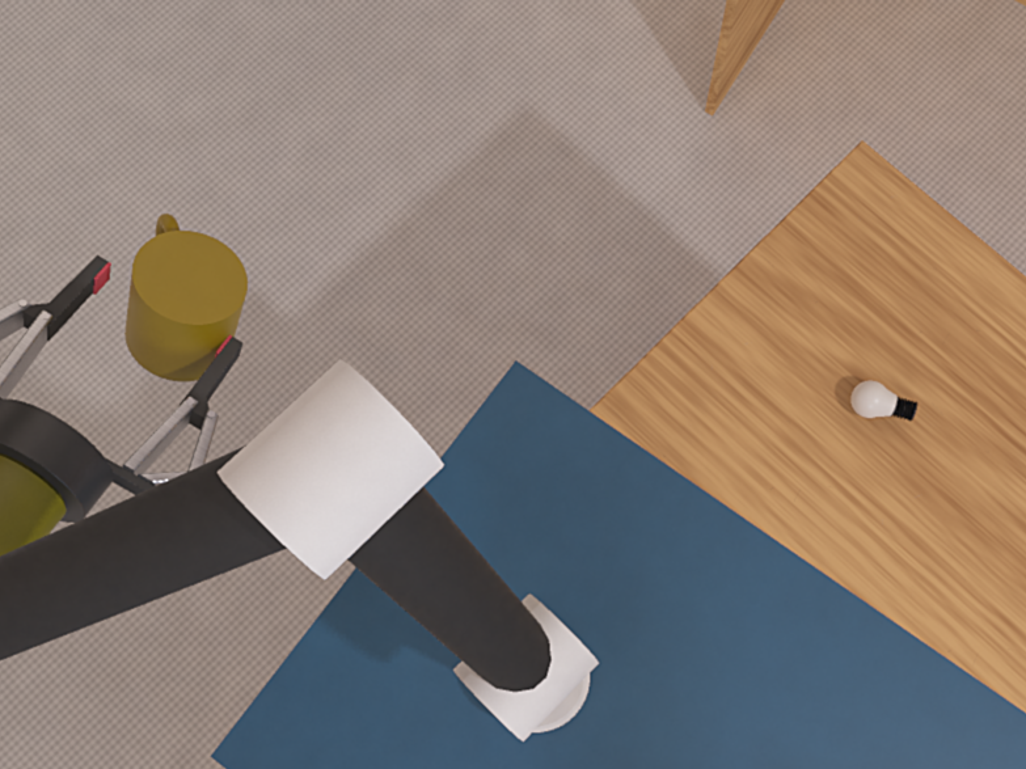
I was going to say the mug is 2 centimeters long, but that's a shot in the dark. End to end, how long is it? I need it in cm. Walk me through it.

Distance from the camera ≈ 72.4 cm
Endpoints: (146, 369), (214, 239)
Span in the image = √((214 − 146)² + (369 − 239)²) = 147 px
Focal length ≈ 1100 px
Actual span = distance from the camera × span in the image / focal length = 72.4 × 147 / 1100 = 9.7 cm
